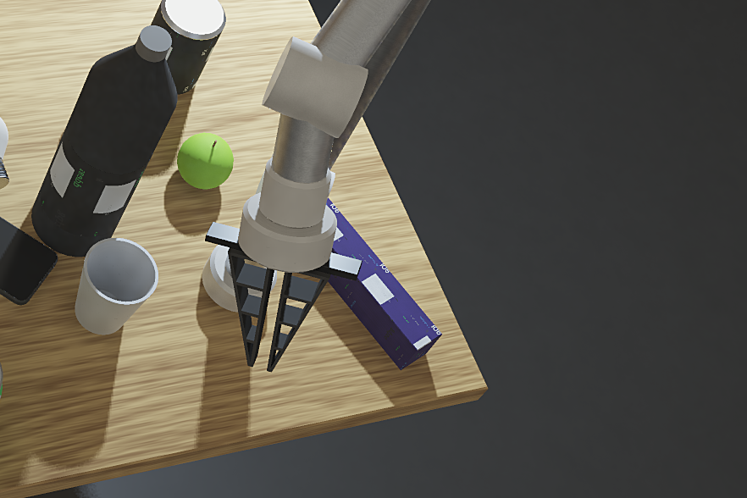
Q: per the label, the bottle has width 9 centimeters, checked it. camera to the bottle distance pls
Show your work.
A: Real size ≈ 9.0 cm, as given
Opposite edges: (68, 119), (149, 159)
Size in pixels = √((149 - 68)² + (159 - 119)²) = 90 px
Focal length ≈ 1760 px
Depth = focal length · real size / size in pixels = 1760 · 9.0 / 90 = 176.0 cm
